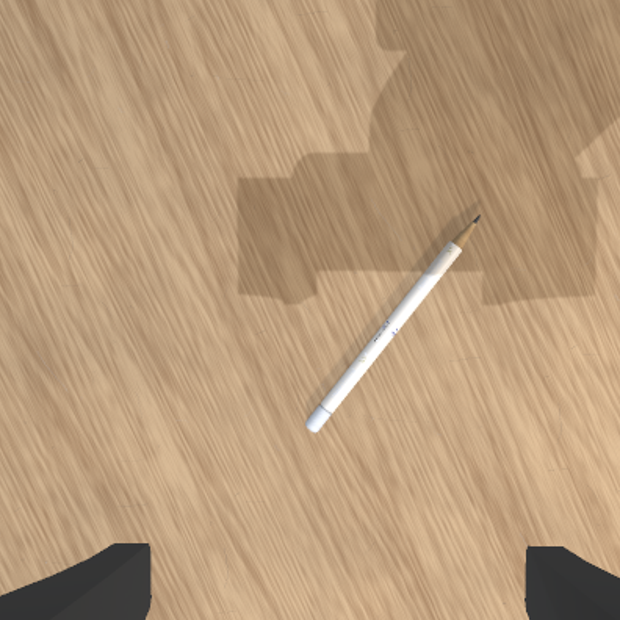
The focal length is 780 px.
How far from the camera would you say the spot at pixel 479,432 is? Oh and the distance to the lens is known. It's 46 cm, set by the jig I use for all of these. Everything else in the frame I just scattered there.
46 cm.
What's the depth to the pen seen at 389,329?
45 cm.
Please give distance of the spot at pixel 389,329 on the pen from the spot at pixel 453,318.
4 cm.
